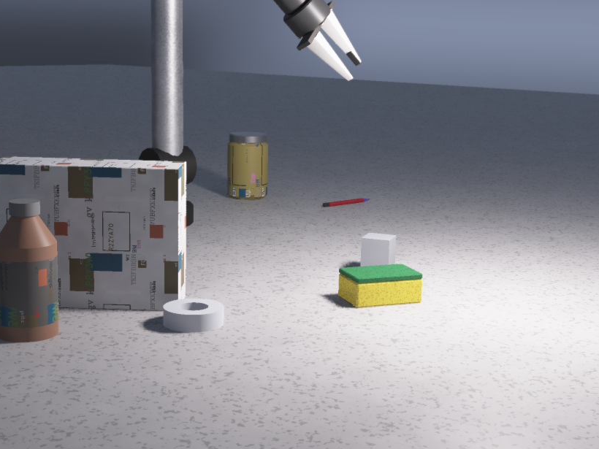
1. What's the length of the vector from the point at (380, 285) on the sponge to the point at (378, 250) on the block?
Around 15.7 cm.
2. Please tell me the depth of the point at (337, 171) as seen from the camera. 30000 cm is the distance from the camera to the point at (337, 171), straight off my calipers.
About 227.9 cm, going by the photo. Is 30000 cm a typo?
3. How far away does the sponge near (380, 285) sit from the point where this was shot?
I'd say 116.9 cm.
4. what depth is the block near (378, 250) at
Roughly 132.1 cm.
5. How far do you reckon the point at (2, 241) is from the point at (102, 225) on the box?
Looks like 13.9 cm.
